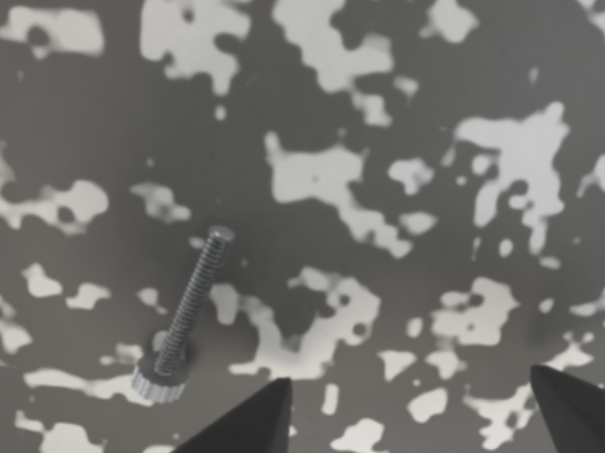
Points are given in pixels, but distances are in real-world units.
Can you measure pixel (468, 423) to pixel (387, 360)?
Around 2.4cm.

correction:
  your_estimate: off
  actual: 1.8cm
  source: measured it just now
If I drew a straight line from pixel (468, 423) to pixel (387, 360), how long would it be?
1.8cm.

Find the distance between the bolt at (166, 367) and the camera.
Around 7.4cm.

